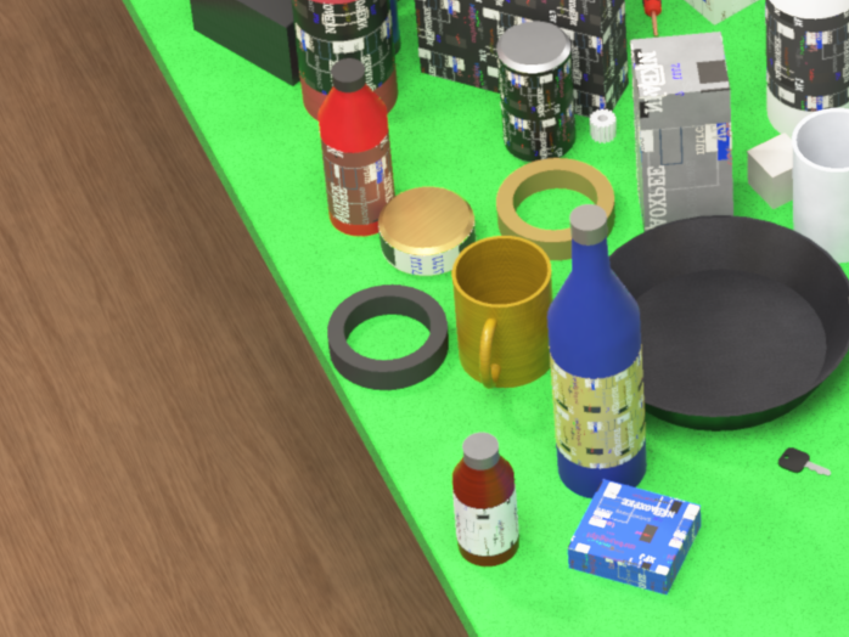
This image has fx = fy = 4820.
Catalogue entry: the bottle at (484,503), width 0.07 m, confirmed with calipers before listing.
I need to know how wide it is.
0.07 m
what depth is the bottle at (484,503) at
5.43 m
